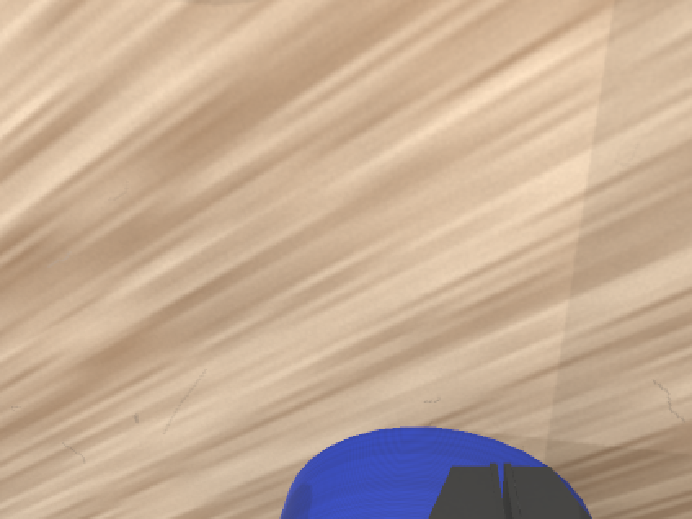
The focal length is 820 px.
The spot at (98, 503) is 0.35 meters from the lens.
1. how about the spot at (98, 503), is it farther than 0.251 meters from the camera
Yes
